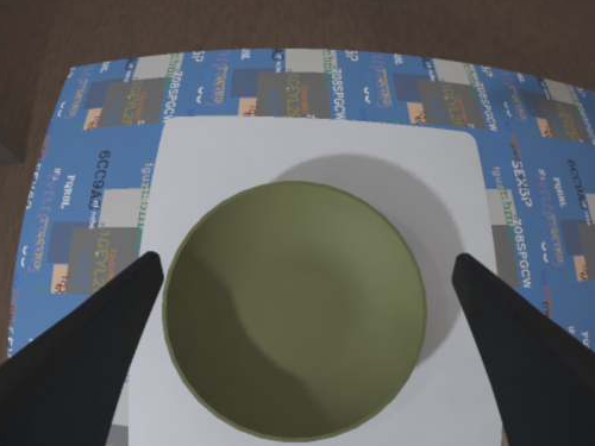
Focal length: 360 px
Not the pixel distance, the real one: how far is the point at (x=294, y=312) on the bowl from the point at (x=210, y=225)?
0.084 m

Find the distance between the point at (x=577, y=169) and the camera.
0.306 m

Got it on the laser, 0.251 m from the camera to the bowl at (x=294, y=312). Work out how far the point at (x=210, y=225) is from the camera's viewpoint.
0.244 m

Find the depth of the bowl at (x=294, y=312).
0.251 m

